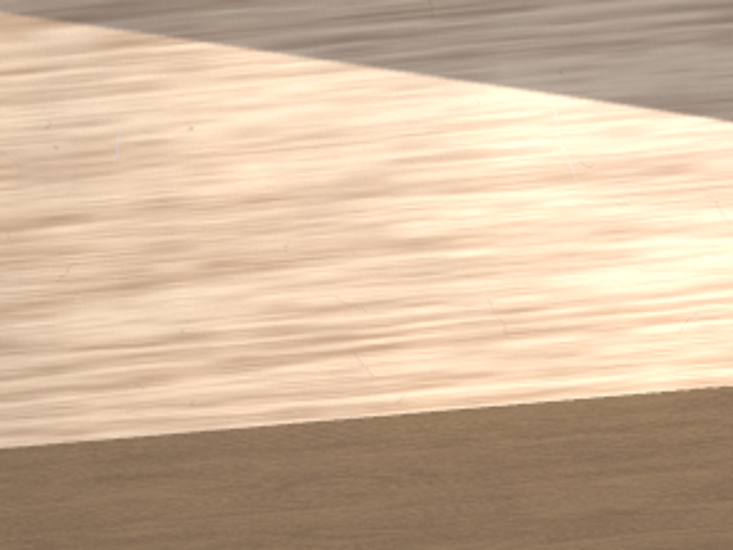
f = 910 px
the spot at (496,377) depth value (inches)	13.7
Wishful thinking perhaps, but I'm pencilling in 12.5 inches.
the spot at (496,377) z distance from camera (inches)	13.7
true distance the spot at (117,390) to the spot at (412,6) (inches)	7.1
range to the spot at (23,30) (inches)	11
